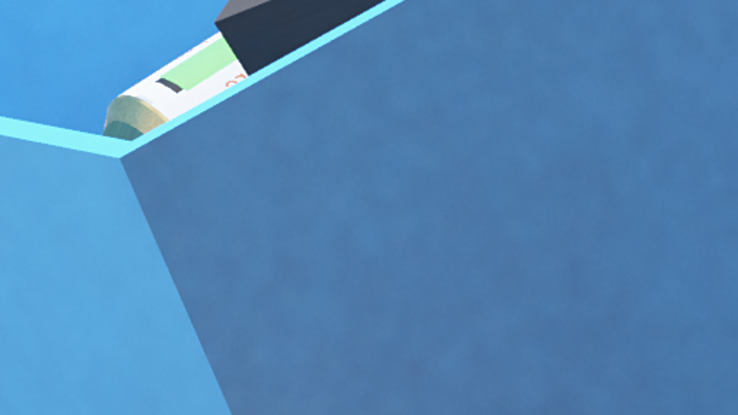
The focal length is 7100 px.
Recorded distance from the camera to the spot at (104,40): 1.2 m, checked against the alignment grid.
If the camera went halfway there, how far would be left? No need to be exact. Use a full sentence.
That comes to 0.6 m.
